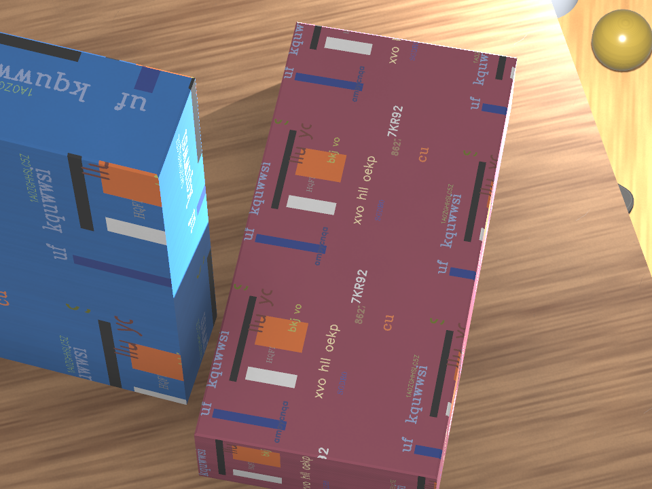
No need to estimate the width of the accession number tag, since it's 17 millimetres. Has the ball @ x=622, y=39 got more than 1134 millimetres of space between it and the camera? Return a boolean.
True
